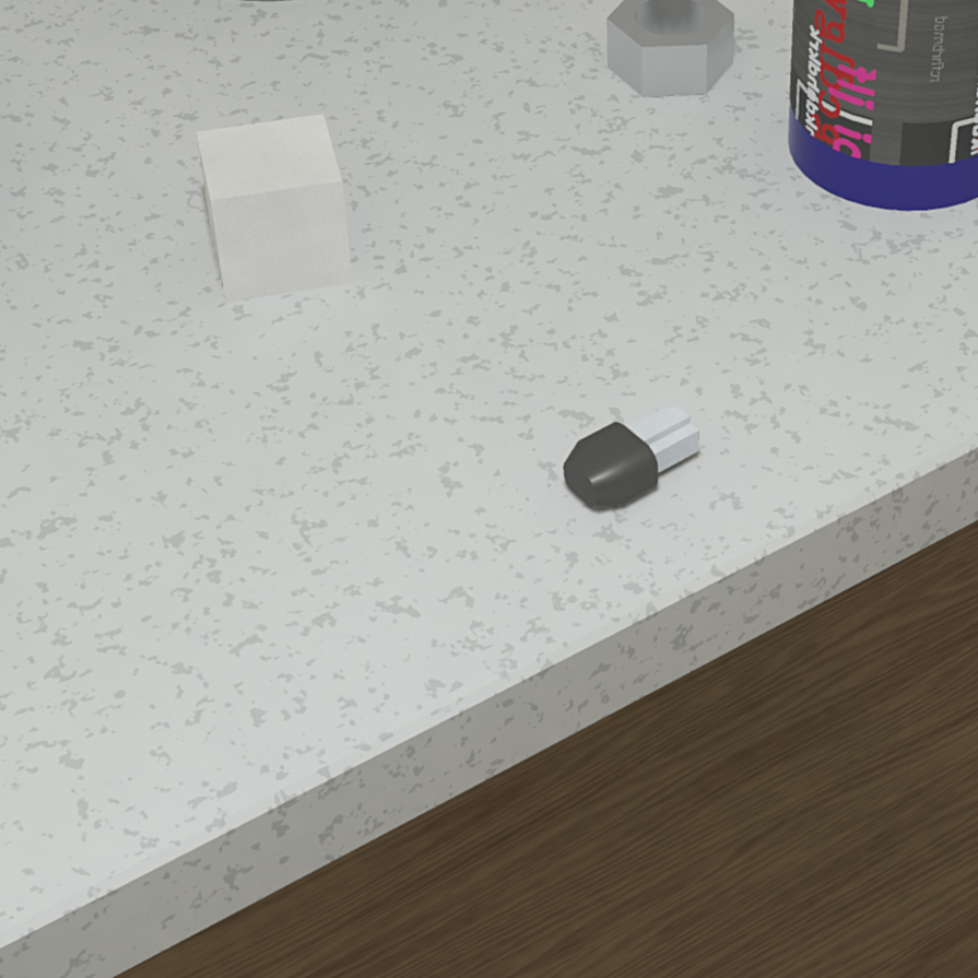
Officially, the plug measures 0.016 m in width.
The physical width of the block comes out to 0.03 m.
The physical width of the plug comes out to 0.016 m.
